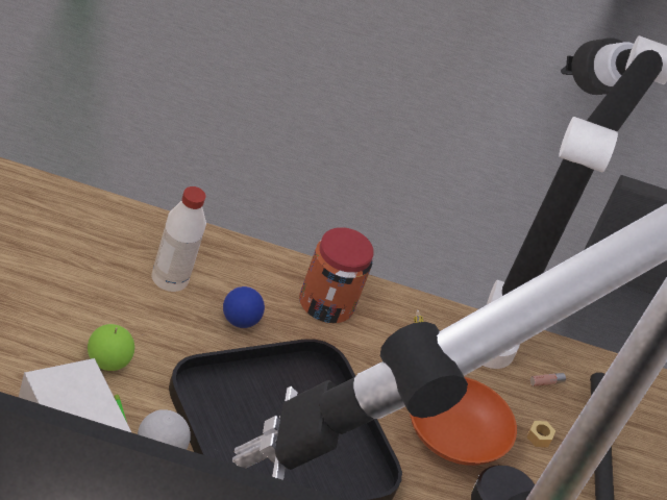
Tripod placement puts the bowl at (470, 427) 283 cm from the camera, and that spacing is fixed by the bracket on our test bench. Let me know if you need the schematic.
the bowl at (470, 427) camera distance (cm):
283
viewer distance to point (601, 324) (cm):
428
